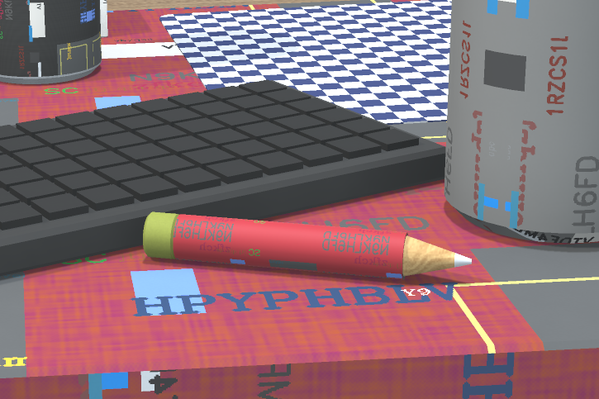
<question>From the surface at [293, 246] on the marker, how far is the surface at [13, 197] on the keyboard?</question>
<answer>About 10.8 centimetres.</answer>
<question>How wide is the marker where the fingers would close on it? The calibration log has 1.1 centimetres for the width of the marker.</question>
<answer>1.1 centimetres.</answer>
